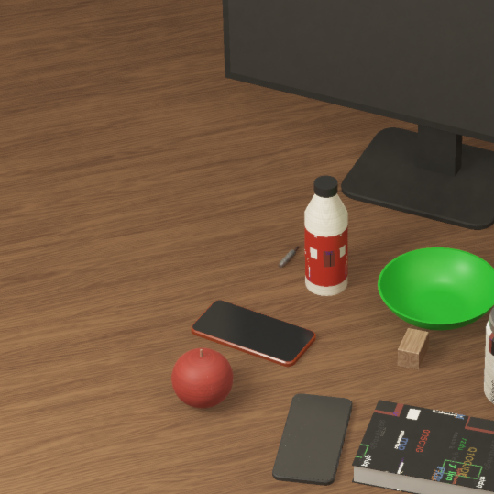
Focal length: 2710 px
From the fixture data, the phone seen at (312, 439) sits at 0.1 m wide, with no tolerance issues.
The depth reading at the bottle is 4.61 m.
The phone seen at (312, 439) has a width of 0.1 m.
